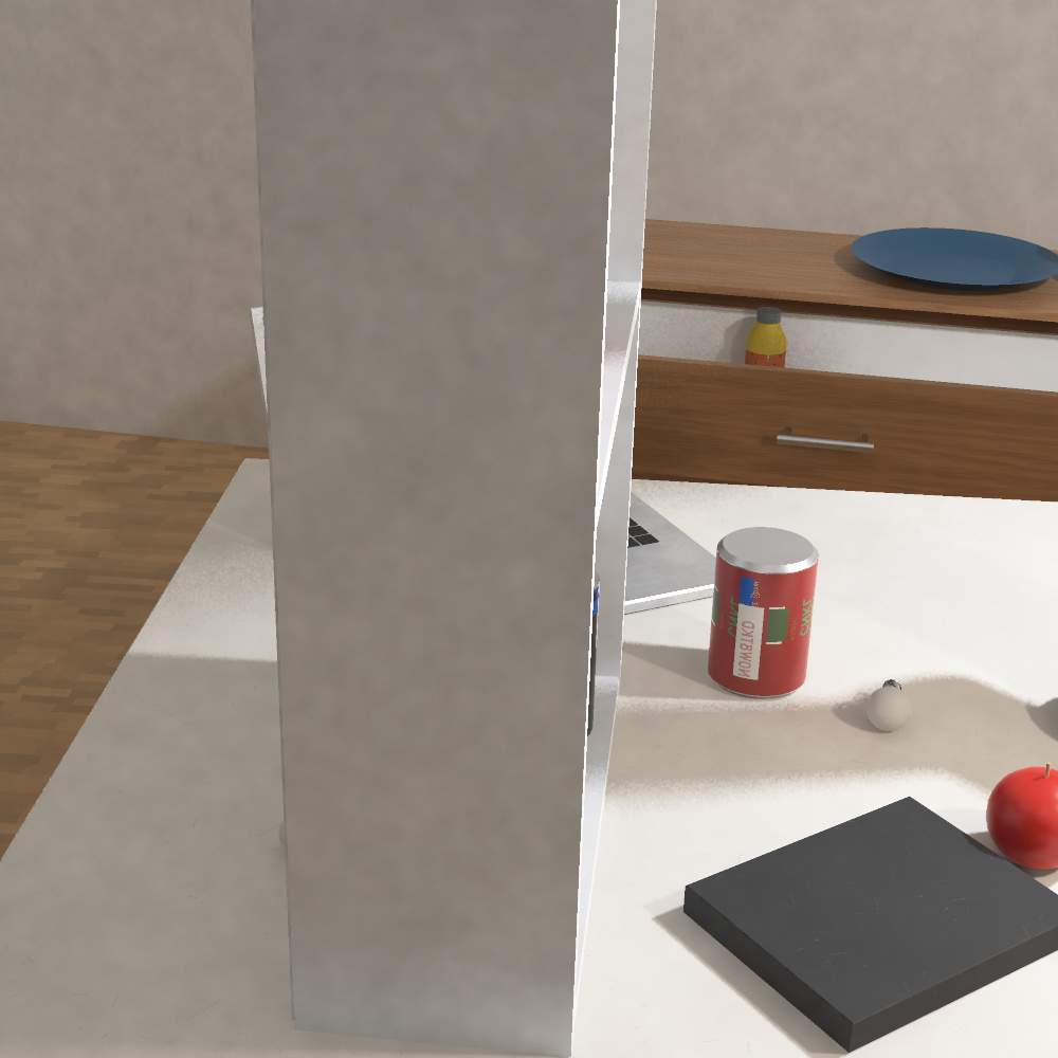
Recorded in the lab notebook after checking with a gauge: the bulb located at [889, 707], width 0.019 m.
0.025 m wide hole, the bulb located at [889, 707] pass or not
yes
